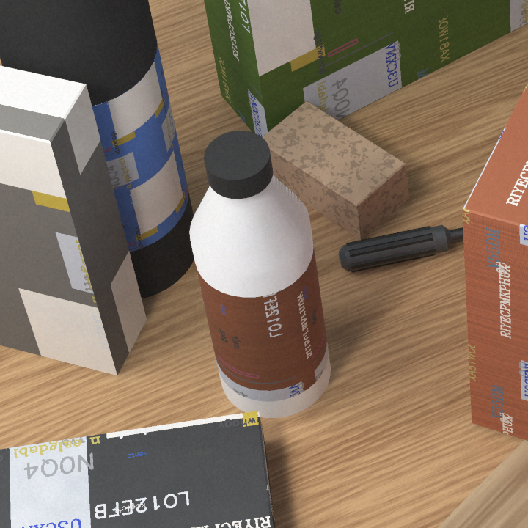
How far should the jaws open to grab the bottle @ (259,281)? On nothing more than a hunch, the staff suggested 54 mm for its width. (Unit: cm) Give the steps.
Depth ≈ 91.5 cm
Edge pixels: (199, 283), (316, 265)
Apparent size = √((316 - 199)² + (283 - 265)²) = 118 px
Focal length ≈ 1930 px
True size = depth · apparent size / focal length = 91.5 · 118 / 1930 = 5.6 cm
